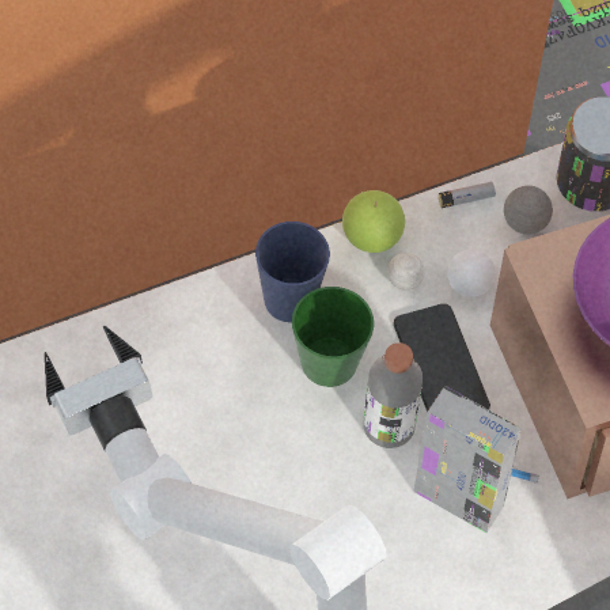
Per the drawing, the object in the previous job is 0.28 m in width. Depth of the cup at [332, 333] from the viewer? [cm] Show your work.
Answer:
Physical span ~ 8.7 cm
Endpoints: (295, 336), (371, 336)
Span in the image = 371 - 295 = 76 px
Focal length ~ 2860 px
Distance = focal length * physical span / span in the image = 2860 * 8.7 / 76 = 327.4 cm
